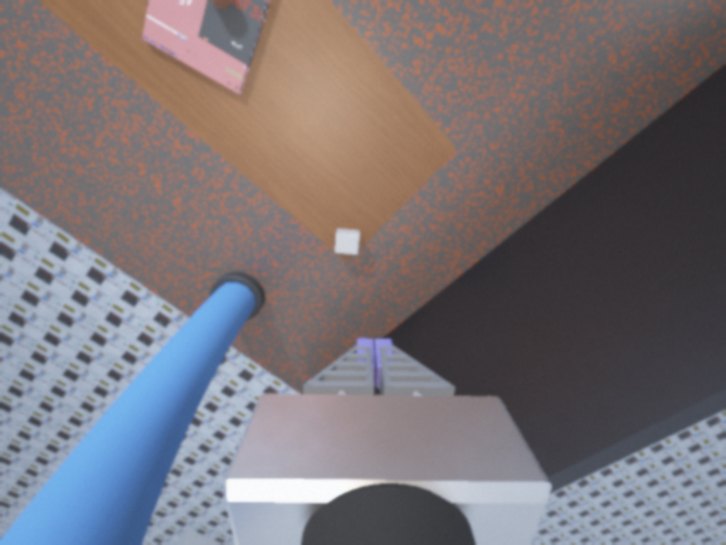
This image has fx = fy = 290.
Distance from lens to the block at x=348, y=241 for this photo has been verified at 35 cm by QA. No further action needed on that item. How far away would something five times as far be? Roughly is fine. 175 cm
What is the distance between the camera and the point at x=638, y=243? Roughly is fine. Around 23 cm
